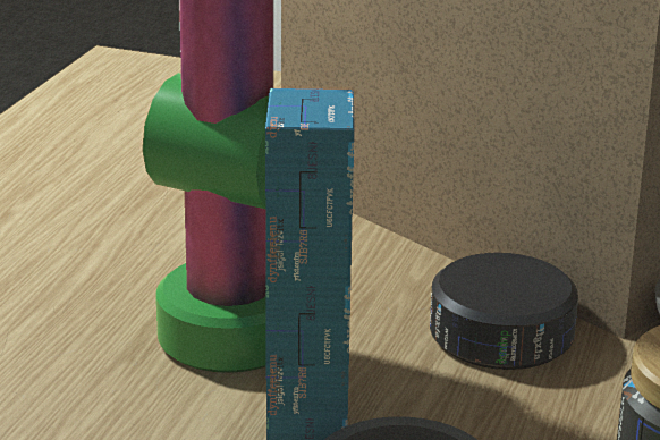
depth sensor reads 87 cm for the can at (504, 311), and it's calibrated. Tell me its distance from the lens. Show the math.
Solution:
Depth = 87.0 cm (given)
There's nothing to calculate: the depth is 87.0 cm.
